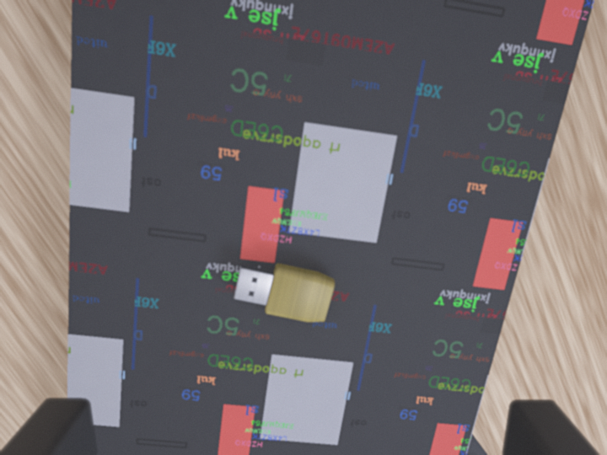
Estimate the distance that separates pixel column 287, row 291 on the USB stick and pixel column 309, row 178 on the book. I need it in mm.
41 mm.
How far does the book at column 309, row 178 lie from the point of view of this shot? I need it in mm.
153 mm.
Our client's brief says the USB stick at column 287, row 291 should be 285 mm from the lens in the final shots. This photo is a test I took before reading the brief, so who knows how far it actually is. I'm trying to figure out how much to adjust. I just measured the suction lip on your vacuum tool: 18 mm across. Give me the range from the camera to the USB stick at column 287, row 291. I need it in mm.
156 mm.
